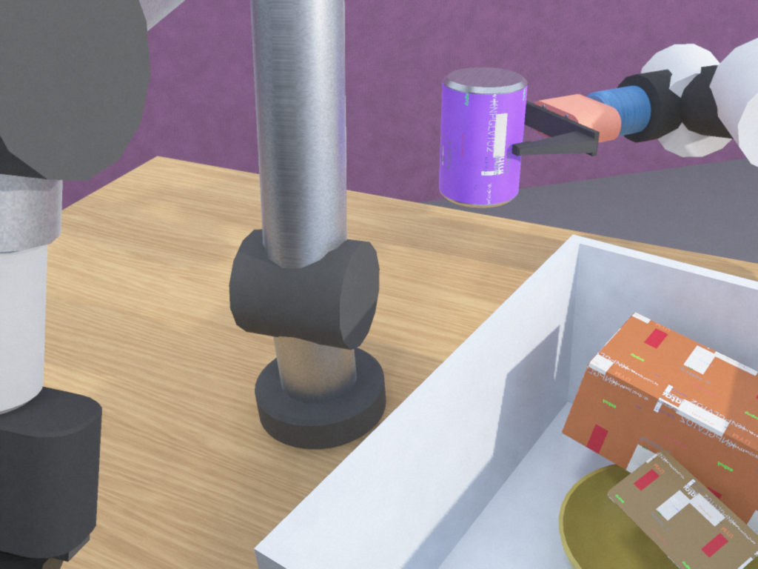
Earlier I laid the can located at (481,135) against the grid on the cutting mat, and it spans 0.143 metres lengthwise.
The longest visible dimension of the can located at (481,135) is 0.143 metres.
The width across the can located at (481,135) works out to 0.082 metres.
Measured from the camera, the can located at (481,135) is 0.801 metres away.
